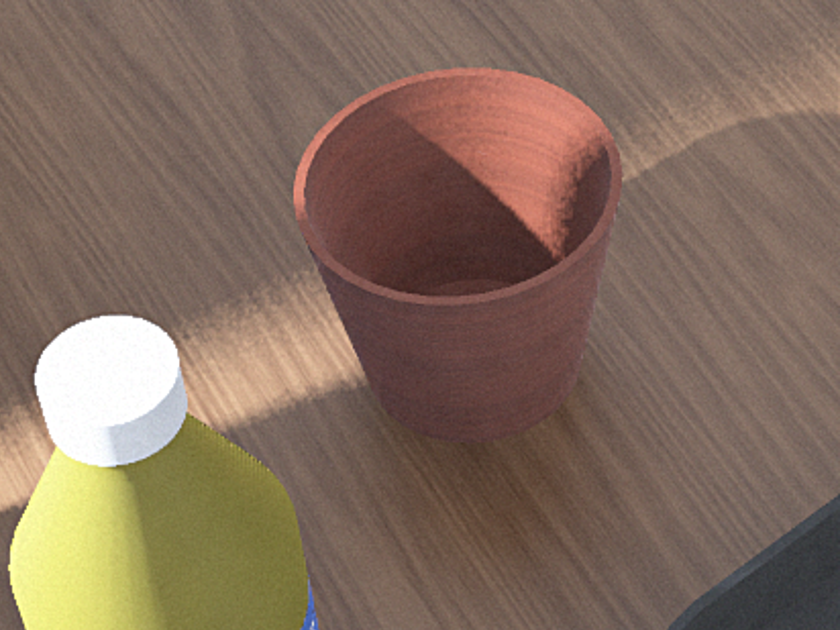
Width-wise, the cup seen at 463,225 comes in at 9 cm.
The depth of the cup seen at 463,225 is 81 cm.
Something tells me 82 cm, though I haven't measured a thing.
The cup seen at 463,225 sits 81 cm from the camera.
